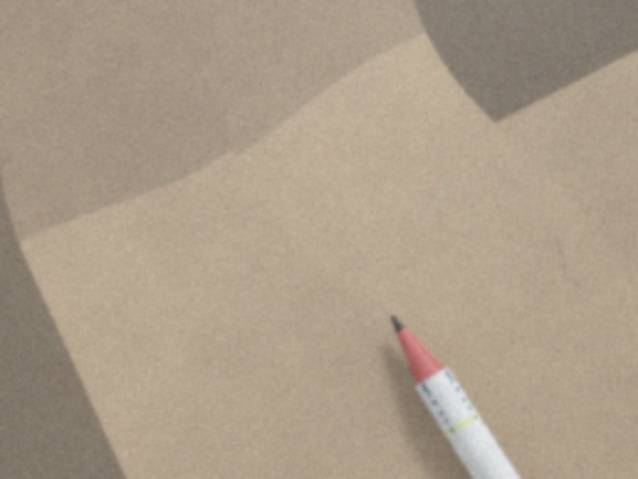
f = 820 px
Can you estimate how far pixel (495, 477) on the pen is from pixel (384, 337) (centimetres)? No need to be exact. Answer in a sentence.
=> The Euclidean distance from pixel (495, 477) on the pen to pixel (384, 337) measures 4 cm.
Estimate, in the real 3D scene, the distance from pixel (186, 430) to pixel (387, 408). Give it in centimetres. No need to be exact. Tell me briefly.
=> Straight-line distance, pixel (186, 430) to pixel (387, 408): 4 cm.
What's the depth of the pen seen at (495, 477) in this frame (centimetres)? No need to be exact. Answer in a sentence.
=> The pen seen at (495, 477) has a depth from the camera of 17 cm.
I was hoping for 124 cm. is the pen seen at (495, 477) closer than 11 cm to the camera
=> no
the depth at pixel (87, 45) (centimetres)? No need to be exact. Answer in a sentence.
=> The camera sees pixel (87, 45) at a depth of 20 cm.
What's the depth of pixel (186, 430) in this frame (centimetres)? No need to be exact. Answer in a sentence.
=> Pixel (186, 430) has a depth from the camera of 18 cm.
